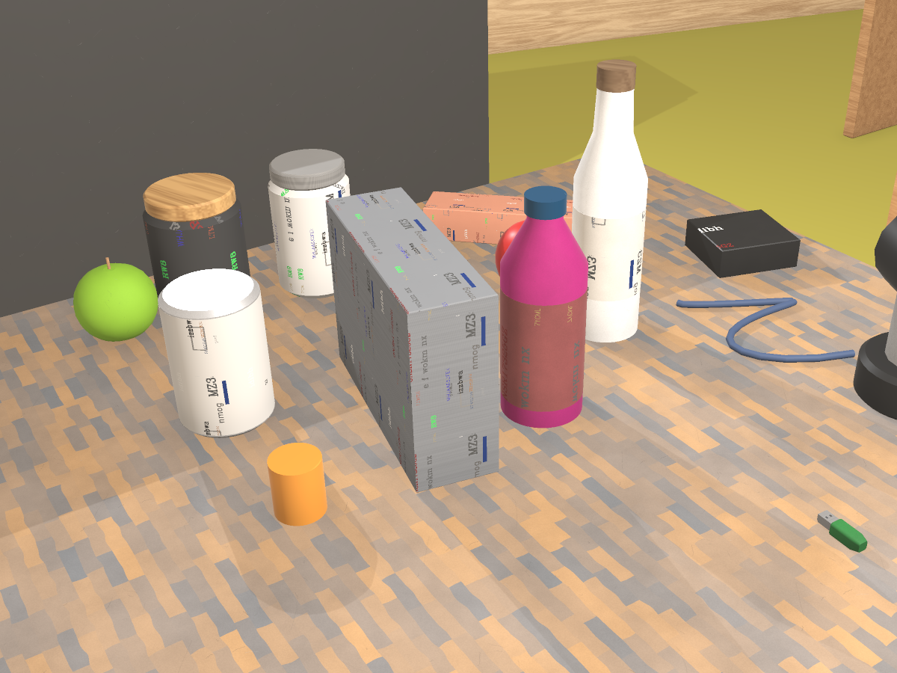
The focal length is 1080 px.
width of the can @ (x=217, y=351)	7.2 cm
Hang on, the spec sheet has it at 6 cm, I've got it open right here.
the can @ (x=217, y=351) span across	6 cm
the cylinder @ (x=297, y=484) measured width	3 cm
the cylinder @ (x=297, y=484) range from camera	59.5 cm
